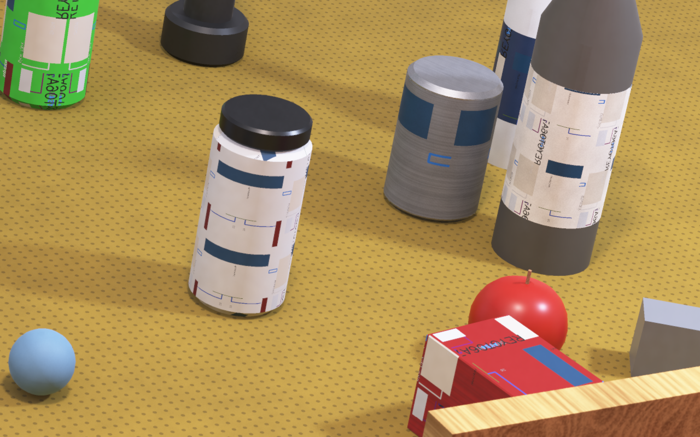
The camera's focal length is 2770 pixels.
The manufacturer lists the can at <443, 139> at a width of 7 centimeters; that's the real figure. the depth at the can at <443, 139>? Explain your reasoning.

Actual size: about 7.0 cm, as given
Endpoints: (395, 129), (490, 148)
Size in the image = sqrt((490 - 395)^2 + (148 - 129)^2) = 97 px
Distance from the camera = focal length * actual size / size in the image = 2770 * 7.0 / 97 = 199.9 cm
